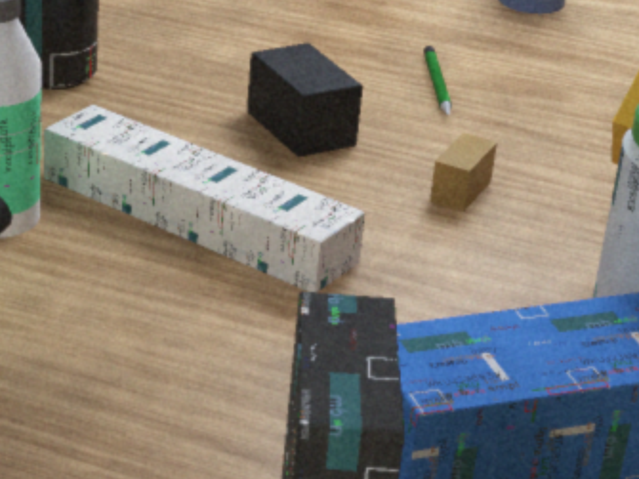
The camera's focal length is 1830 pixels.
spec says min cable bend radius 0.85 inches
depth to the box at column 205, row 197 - 42.5 inches
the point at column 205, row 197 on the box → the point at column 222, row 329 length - 3.8 inches
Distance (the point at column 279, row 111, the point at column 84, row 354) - 11.4 inches
